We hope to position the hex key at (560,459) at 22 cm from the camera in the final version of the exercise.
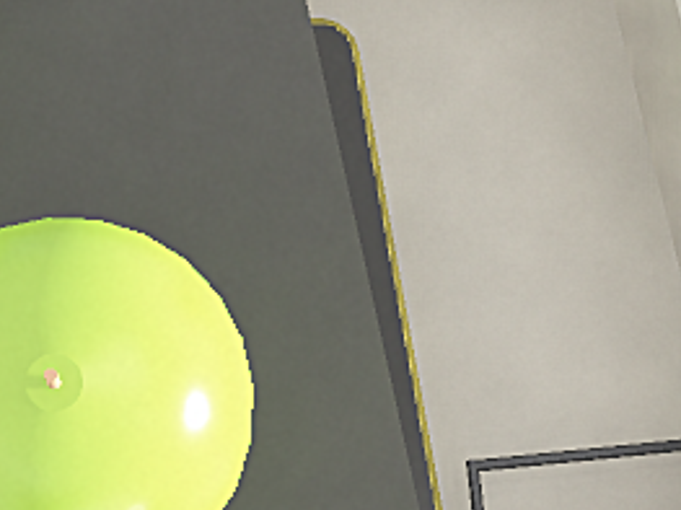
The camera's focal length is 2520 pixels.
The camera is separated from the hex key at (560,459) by 65 cm.
